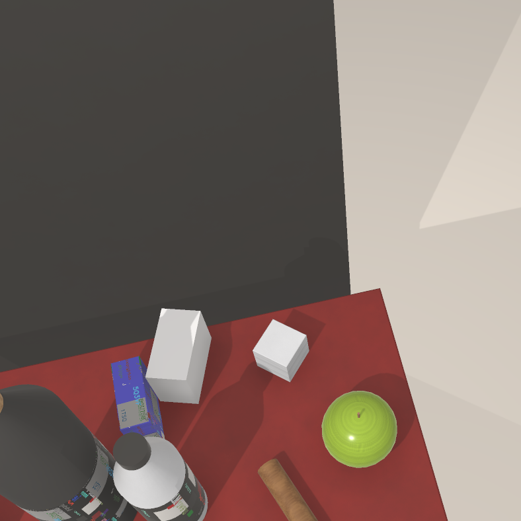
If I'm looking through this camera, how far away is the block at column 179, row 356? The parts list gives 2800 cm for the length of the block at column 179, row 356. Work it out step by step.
2800 cm can't be right, so I'll go by the picture.
True span ≈ 10.6 cm
Edge pixels: (169, 401), (187, 310)
Span in pixels = √((187 − 169)² + (401 − 310)²) = 93 px
Focal length ≈ 800 px
Depth = focal length × true span / span in pixels = 800 × 10.6 / 93 = 91.2 cm
